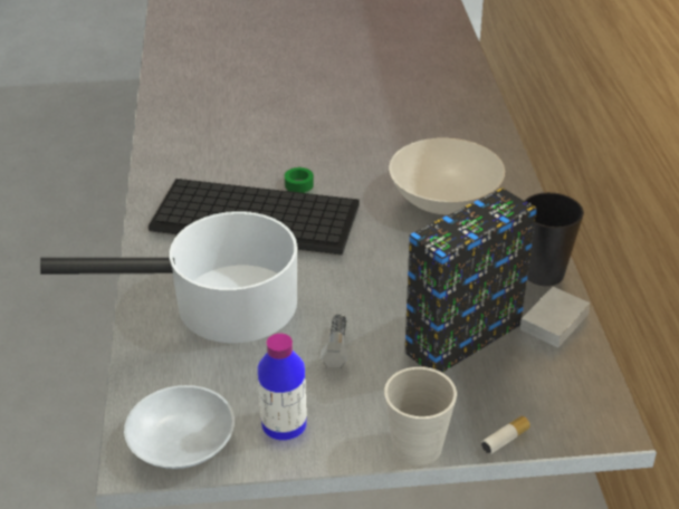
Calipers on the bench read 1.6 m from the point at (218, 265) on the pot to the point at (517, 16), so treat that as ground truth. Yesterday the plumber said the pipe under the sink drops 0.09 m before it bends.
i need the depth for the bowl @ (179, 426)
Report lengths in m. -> 1.74 m
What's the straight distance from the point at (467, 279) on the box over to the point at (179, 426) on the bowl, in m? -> 0.53 m
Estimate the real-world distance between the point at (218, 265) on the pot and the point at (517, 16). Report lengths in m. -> 1.6 m
